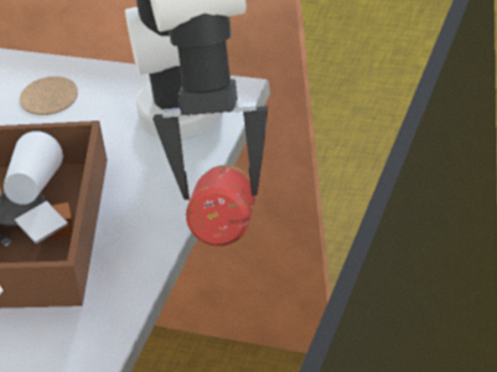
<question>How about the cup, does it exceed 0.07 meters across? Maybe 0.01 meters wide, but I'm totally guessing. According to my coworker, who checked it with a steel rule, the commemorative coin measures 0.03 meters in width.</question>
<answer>nope</answer>
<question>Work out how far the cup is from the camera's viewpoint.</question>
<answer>2.46 meters</answer>
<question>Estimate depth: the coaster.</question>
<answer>2.72 meters</answer>
